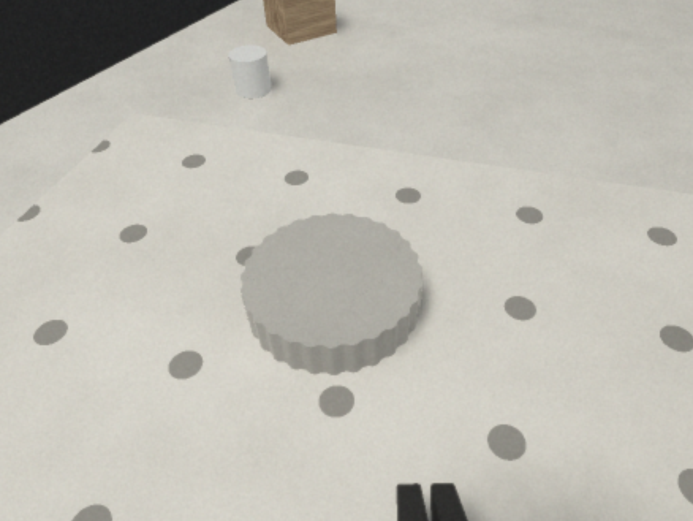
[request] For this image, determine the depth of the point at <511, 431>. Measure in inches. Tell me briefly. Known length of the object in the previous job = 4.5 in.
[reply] The point at <511, 431> sits 5.9 in from the camera.
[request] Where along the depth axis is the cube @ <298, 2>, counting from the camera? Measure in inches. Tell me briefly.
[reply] The depth of the cube @ <298, 2> is 12.5 in.
